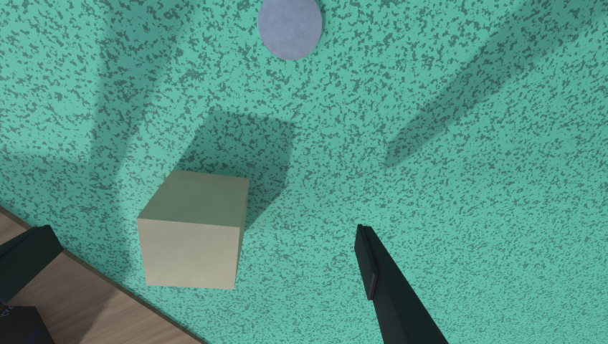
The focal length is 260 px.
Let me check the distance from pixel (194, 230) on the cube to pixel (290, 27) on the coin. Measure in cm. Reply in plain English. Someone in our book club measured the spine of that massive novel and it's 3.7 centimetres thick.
About 6.6 centimetres apart.
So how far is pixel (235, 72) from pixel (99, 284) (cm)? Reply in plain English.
Roughly 11.9 centimetres.
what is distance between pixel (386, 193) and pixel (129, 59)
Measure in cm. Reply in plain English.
Roughly 10.4 centimetres in a straight line.
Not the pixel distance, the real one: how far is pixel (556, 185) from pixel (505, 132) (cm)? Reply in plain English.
approx 4.4 centimetres
